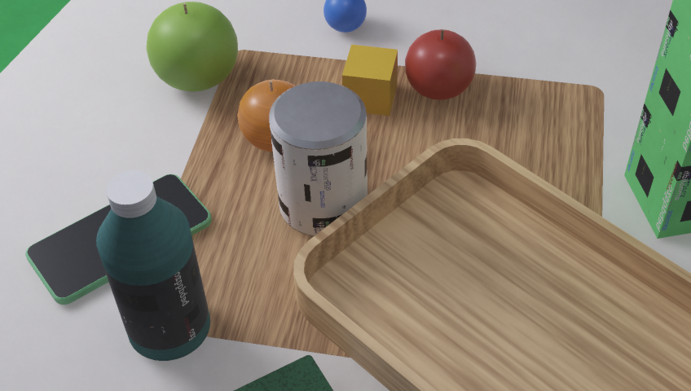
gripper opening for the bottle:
6.1 centimeters.
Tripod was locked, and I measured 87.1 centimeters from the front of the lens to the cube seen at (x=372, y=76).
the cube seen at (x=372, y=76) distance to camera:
87.1 centimeters.
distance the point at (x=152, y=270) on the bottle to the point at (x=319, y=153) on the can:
15.7 centimeters.
